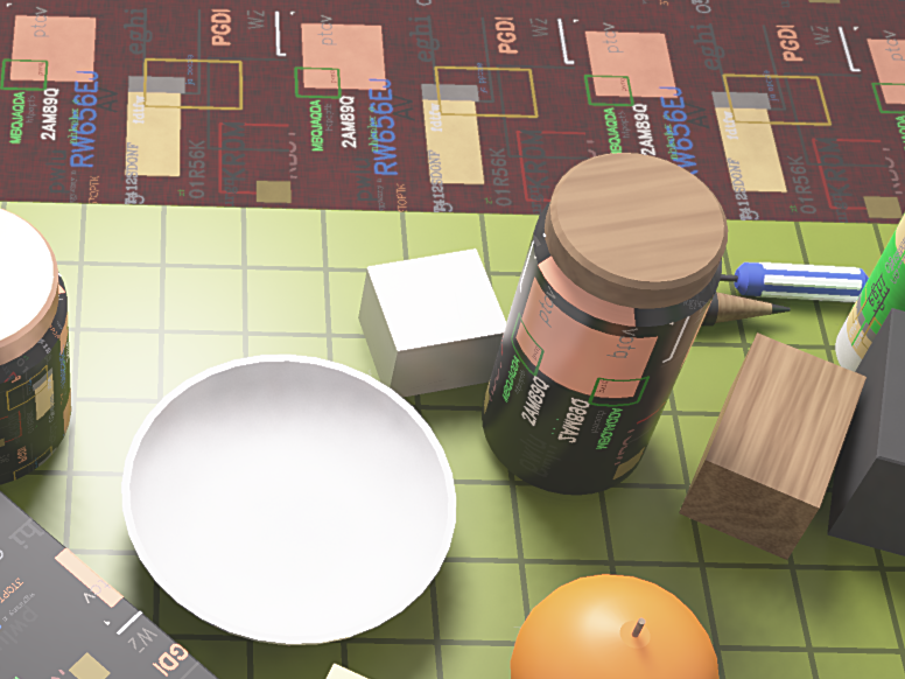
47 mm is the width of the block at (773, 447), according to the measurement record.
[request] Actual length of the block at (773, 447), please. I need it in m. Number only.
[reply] 0.081
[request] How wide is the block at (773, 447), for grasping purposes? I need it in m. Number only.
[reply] 0.047
